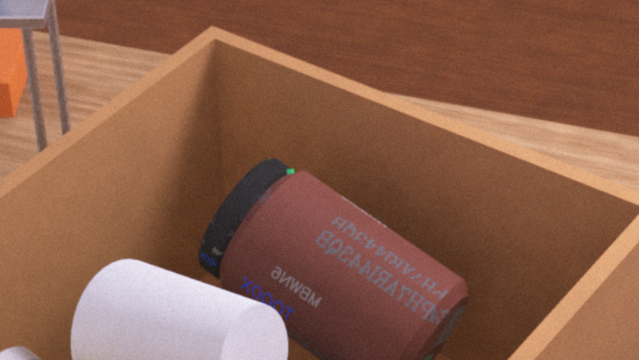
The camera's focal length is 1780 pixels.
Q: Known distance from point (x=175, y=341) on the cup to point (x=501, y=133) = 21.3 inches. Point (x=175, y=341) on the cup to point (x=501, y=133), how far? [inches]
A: 21.3
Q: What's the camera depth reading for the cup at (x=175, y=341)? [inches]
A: 37
